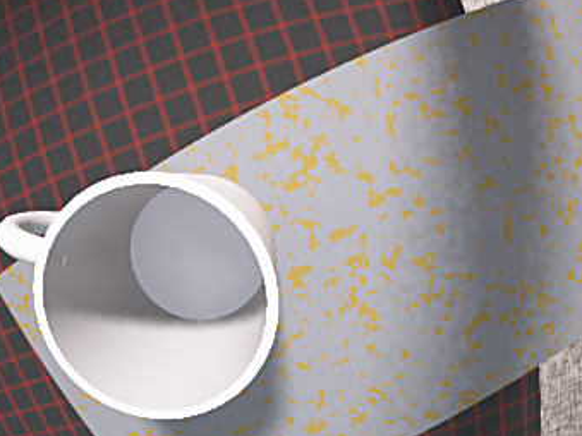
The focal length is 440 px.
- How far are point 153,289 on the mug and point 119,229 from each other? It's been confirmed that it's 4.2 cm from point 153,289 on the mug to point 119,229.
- 4.2 cm.
